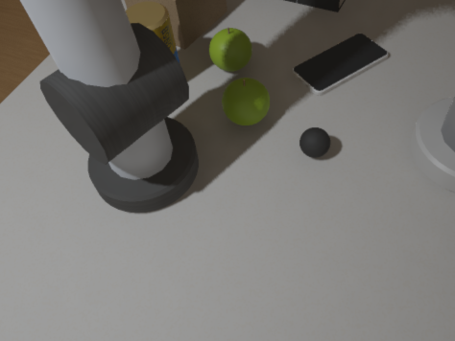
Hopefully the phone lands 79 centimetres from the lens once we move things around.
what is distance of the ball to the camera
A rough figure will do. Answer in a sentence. It's 58 centimetres away.
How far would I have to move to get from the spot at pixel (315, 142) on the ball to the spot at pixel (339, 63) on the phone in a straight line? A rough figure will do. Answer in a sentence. They're about 18 centimetres apart.
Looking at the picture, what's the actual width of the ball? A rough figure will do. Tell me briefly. Close to 4 centimetres.
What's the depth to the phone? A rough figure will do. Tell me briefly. Roughly 69 centimetres.
